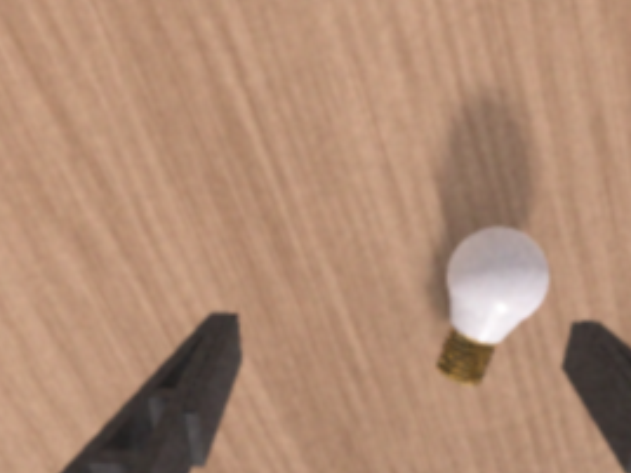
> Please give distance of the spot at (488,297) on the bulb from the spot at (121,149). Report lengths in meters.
About 0.104 m.
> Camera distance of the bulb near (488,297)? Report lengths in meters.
About 0.123 m.
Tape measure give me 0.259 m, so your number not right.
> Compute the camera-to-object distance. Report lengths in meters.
0.259 m.
